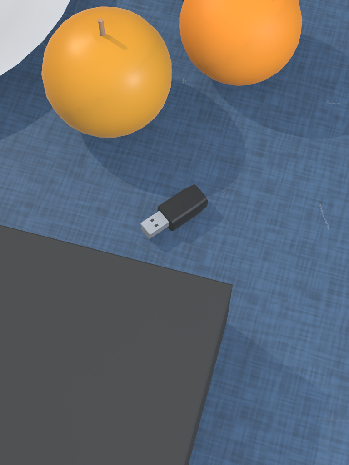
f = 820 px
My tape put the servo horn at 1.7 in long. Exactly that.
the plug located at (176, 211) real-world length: 1.4 in
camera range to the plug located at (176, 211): 16.1 in
